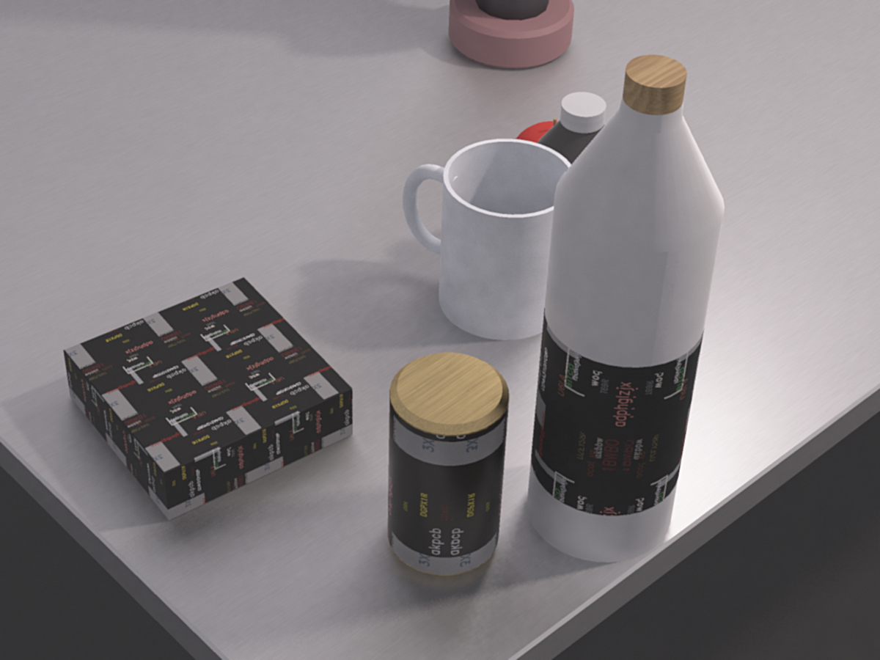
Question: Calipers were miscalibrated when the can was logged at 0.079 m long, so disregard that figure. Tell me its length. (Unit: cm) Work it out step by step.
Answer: Depth ≈ 97.8 cm
Opposite edges: (445, 575), (450, 353)
Size in pixels = √((450 − 445)² + (575 − 353)²) = 222 px
Focal length ≈ 1720 px
Physical size = depth × size in pixels / focal length = 97.8 × 222 / 1720 = 12.6 cm
